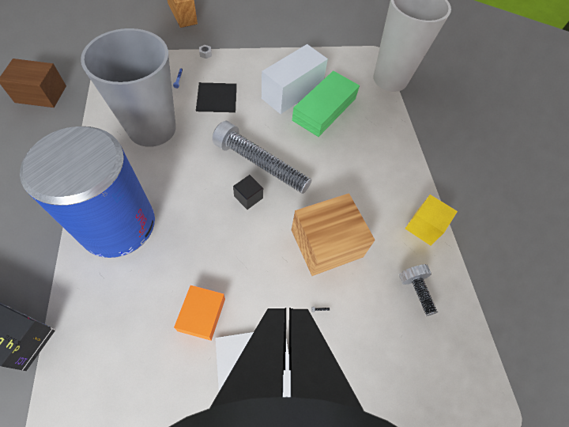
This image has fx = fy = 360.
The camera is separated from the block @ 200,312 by 12.5 inches.
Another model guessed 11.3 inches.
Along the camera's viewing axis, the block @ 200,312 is 12.5 inches out.
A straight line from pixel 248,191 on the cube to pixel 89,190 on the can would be 6 inches long.
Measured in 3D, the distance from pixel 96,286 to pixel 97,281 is 0.2 inches.
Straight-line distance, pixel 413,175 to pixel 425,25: 6.4 inches.
